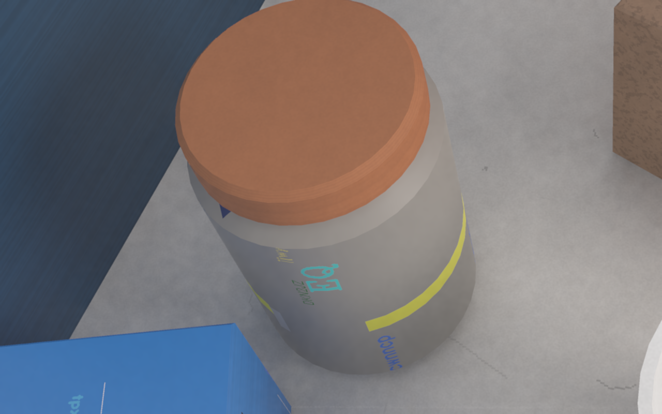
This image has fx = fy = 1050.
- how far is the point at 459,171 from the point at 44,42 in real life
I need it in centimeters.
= 14.9
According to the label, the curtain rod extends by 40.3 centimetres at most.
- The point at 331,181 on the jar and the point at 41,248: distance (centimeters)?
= 13.7
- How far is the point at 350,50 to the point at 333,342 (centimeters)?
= 9.3
